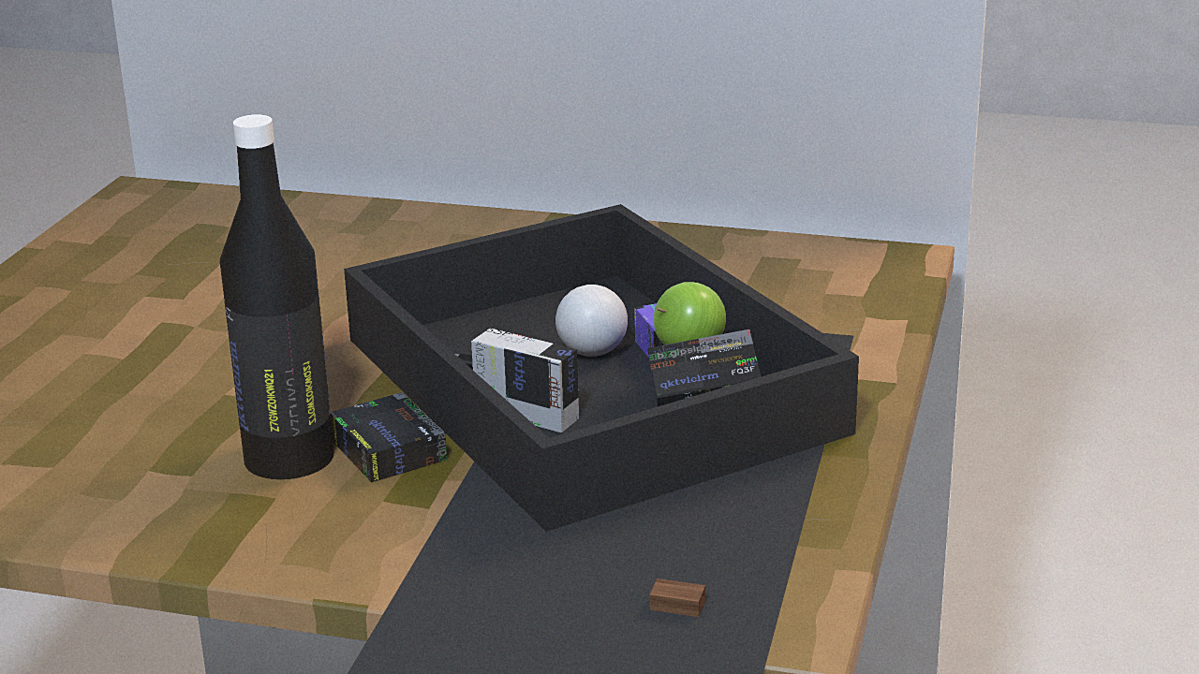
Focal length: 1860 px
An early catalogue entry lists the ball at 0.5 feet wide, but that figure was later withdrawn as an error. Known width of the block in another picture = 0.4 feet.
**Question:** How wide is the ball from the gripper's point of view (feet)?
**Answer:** 0.2

